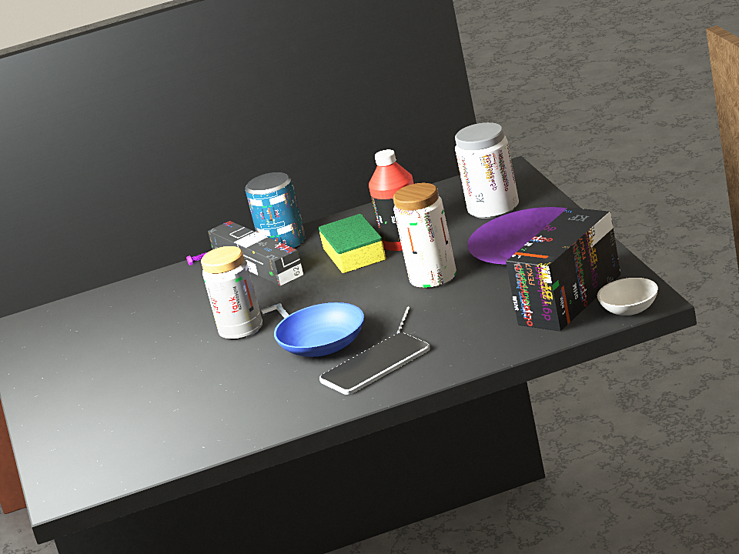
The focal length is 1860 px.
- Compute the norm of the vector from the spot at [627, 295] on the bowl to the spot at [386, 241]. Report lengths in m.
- 0.45 m
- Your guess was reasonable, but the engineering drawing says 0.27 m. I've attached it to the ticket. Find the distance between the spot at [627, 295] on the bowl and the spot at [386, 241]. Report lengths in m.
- 0.27 m
